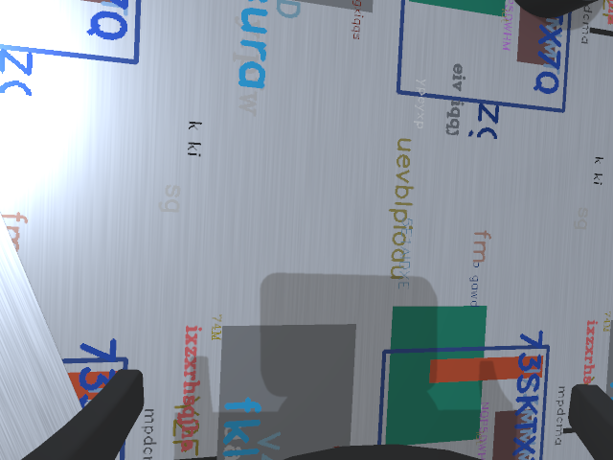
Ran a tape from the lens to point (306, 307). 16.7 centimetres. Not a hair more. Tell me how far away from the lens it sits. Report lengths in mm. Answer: 167 mm.
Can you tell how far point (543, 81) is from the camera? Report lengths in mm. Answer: 186 mm.
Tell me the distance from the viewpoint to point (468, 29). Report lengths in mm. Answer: 178 mm.
